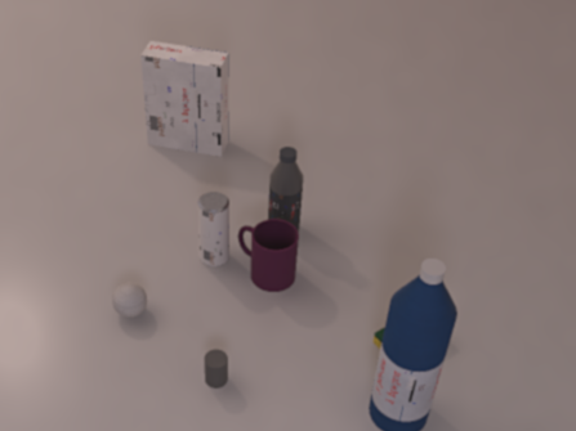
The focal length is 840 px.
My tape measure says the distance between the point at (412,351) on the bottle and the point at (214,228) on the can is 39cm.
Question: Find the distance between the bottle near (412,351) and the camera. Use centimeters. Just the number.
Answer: 95.9

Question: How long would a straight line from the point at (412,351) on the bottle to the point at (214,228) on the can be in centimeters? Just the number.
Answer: 39

